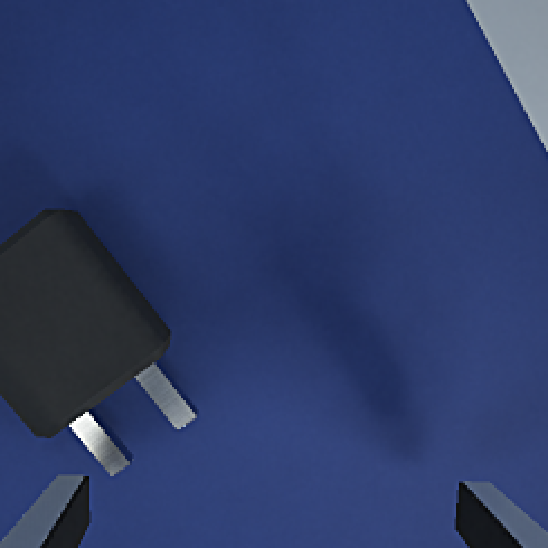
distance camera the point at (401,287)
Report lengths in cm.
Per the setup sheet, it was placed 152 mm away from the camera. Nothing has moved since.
15.2cm.
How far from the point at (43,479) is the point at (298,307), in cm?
10.2cm.
